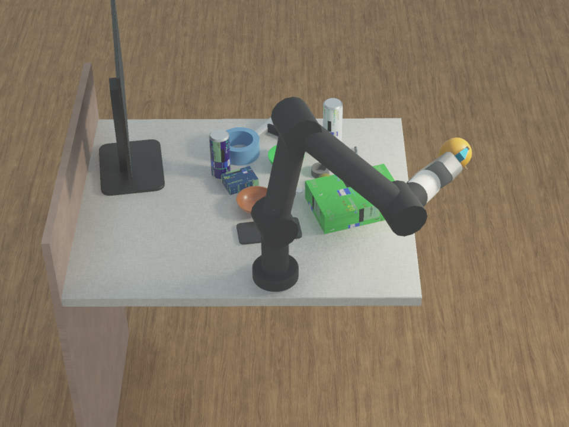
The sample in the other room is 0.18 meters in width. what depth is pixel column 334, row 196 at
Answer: 3.03 meters
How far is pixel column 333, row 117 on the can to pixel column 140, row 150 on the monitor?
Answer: 0.54 meters
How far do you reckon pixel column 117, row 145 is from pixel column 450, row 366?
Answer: 1.41 meters
